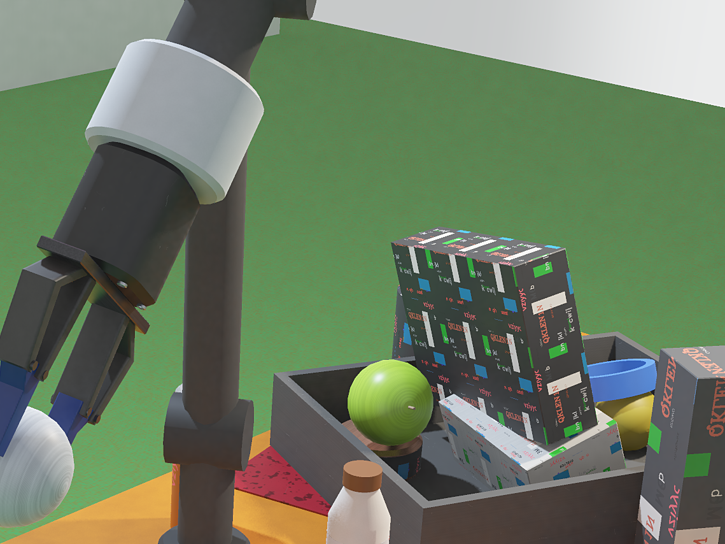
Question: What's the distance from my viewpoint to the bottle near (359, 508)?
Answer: 50.2 in

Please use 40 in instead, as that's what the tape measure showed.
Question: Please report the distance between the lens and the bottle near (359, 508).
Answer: 40 in

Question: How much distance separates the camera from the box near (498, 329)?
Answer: 46.4 in

